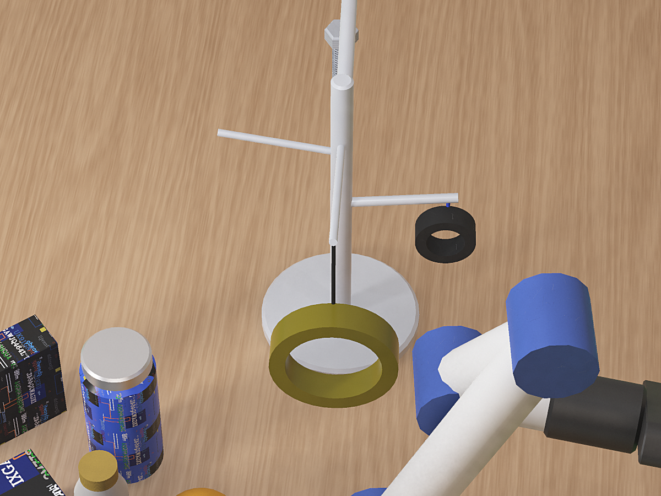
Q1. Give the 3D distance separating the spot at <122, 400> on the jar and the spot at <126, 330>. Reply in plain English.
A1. Approximately 0.06 metres.

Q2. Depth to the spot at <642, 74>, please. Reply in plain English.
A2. Close to 2.2 metres.

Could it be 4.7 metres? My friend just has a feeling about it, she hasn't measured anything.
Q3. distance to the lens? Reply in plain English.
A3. 2.2 metres.

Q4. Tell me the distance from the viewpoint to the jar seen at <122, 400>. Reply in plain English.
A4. It's about 1.79 metres away.

